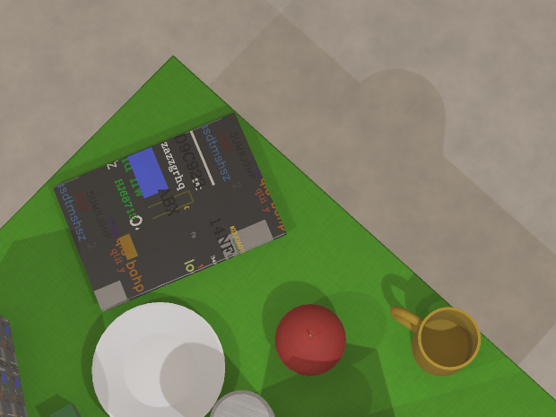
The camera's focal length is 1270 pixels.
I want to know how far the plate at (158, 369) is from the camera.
143 centimeters
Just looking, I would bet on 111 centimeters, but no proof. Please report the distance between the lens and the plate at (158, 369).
143 centimeters
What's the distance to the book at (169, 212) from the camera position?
145 centimeters
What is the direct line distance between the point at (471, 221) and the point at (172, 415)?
82 centimeters
